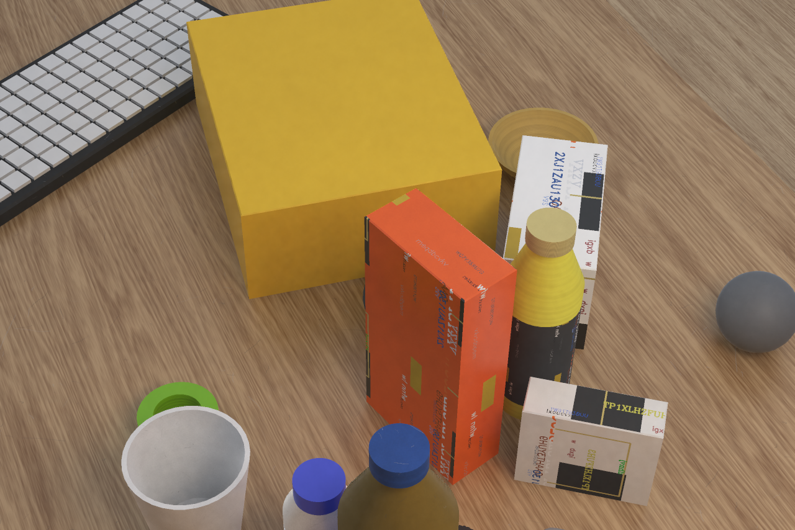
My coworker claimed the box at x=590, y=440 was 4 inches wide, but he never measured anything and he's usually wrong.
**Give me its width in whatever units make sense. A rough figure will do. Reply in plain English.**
I'd put it at 3 inches.

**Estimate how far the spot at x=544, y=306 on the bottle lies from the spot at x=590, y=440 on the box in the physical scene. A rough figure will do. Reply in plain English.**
About 3 inches apart.

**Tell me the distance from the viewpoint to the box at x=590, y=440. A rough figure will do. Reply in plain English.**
Estimated at 33 inches.

